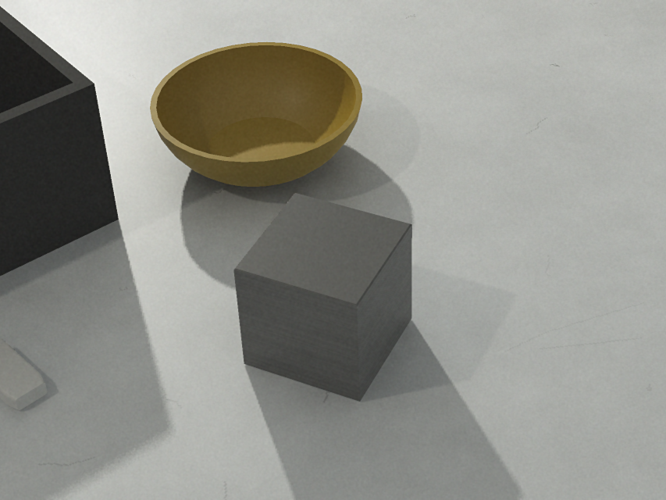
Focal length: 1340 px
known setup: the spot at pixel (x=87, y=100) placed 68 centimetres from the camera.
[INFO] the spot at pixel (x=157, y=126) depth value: 73.2 centimetres
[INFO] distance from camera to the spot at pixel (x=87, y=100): 68 centimetres
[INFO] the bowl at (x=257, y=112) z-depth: 79.7 centimetres
